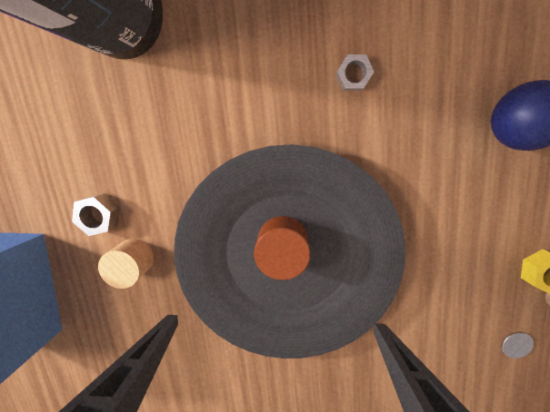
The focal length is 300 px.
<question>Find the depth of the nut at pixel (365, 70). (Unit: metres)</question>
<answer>0.188 metres</answer>
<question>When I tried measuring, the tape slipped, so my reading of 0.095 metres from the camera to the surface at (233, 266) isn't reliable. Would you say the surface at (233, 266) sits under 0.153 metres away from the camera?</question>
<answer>no</answer>
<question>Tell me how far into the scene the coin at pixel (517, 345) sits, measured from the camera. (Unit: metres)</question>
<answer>0.235 metres</answer>
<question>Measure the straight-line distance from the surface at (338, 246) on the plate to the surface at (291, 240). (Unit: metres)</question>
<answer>0.048 metres</answer>
